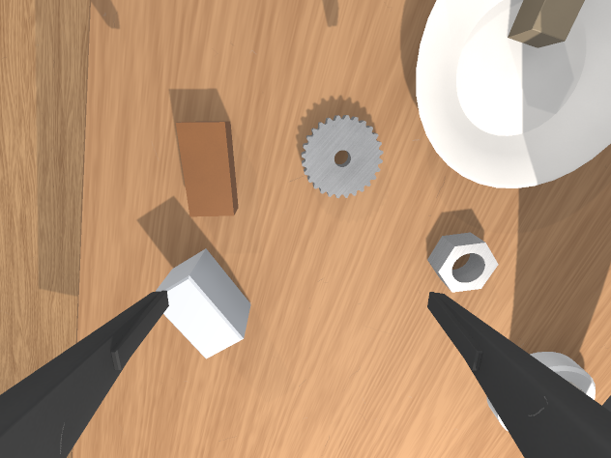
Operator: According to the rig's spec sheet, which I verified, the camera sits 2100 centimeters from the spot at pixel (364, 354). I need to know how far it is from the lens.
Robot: It looks closer to 27.8 centimeters, so I'd double-check that 2100 centimeters.
